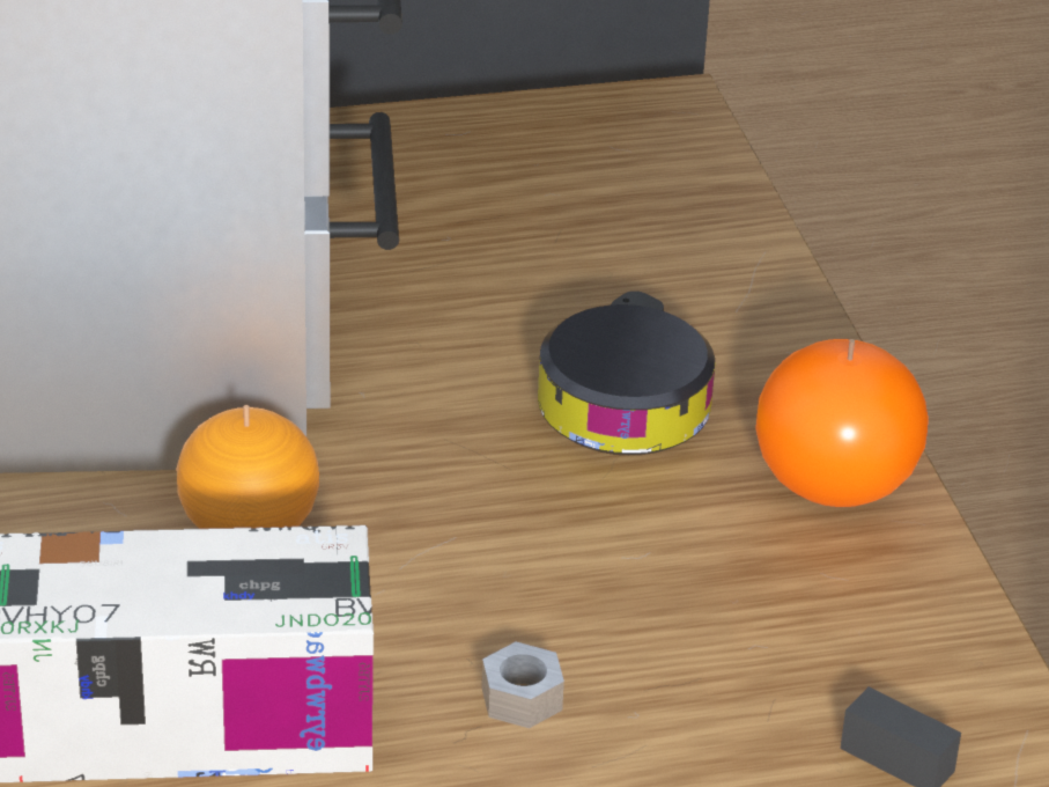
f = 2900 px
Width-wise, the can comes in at 0.083 m.
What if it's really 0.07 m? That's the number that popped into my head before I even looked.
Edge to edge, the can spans 0.083 m.
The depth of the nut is 1.255 m.
